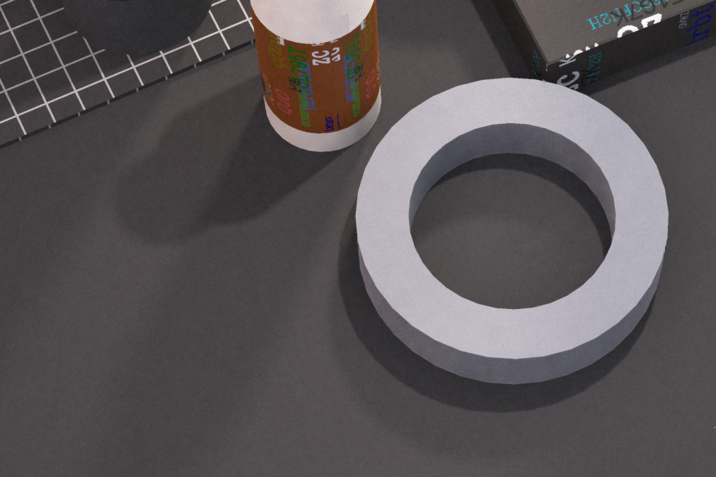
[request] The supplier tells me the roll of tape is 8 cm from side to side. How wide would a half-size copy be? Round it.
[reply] That would be 4 cm.
